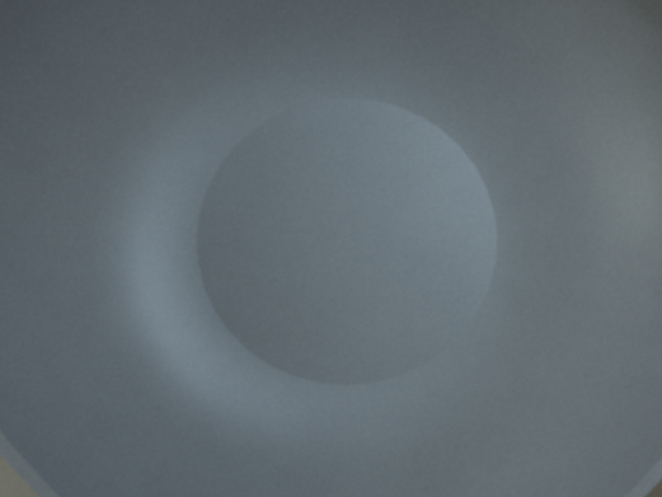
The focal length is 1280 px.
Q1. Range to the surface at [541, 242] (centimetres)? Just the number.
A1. 34

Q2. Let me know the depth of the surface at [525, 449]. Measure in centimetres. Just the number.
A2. 31.2

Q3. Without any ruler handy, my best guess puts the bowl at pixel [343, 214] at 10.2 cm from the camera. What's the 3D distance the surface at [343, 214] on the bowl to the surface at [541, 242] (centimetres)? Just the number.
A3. 5.3

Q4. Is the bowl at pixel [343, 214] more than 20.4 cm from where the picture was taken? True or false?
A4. True

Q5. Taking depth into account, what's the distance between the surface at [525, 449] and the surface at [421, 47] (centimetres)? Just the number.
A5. 11.5

